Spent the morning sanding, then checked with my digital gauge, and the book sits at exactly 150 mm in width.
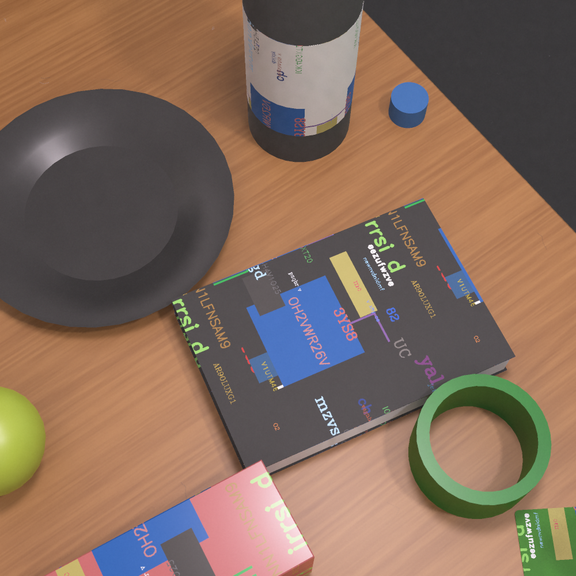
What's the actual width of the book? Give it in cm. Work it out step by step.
True size = 15.0 cm (from the question)
There's nothing to calculate: the width is 15.0 cm.
